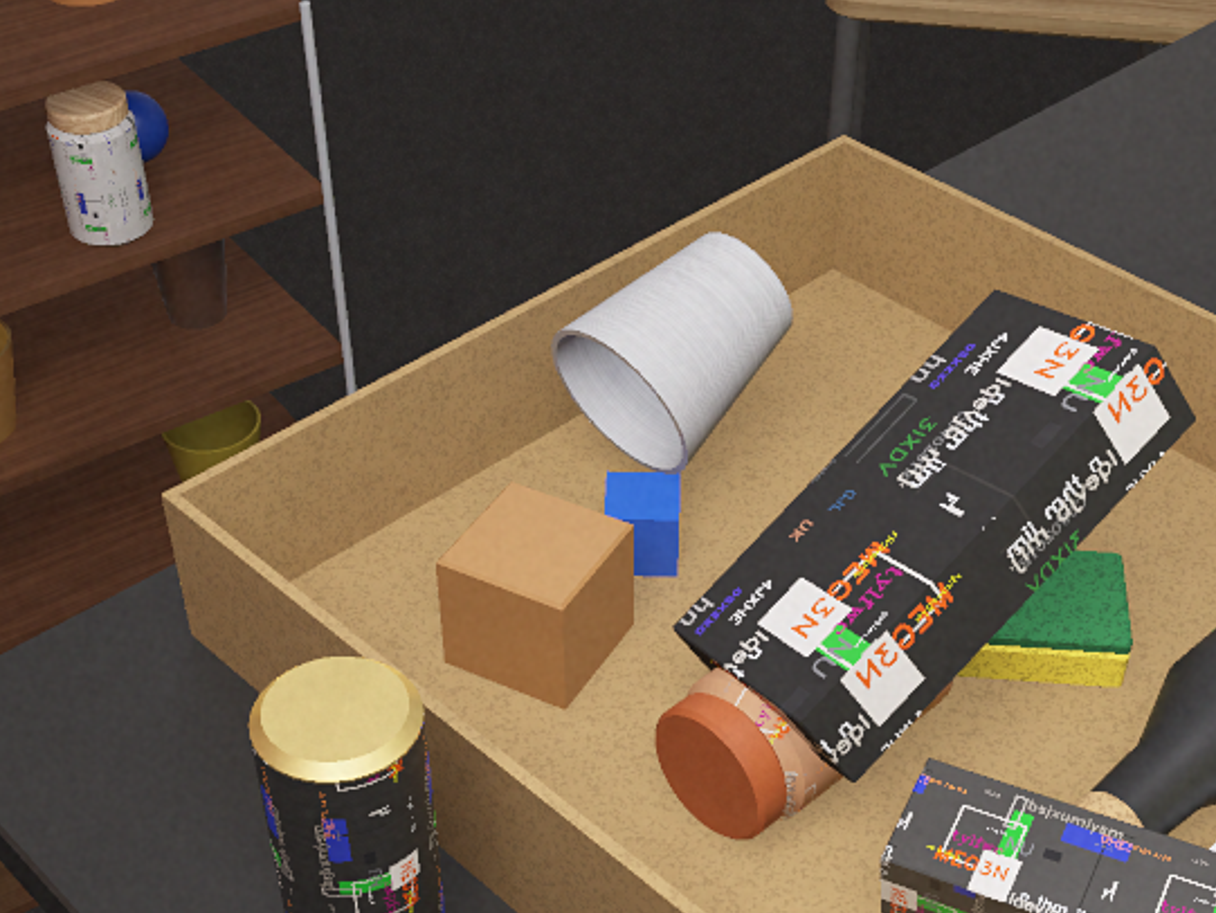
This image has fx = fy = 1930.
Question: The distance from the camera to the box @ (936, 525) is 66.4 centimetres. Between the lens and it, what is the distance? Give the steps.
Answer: Distance from the camera = 66.4 cm (as stated)
No estimate is needed, so the answer is 66.4 cm.
